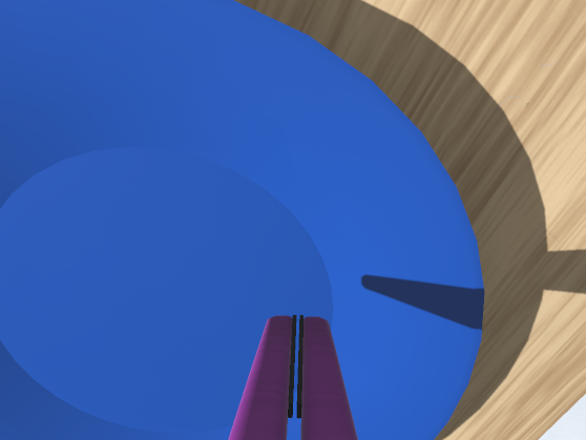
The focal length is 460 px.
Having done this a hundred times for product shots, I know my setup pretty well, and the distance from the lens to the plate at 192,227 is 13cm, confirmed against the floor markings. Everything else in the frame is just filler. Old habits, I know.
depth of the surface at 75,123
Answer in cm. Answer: About 11cm
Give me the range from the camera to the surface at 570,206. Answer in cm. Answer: About 13cm
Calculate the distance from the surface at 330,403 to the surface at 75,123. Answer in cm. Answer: About 9cm
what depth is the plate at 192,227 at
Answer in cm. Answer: 13cm
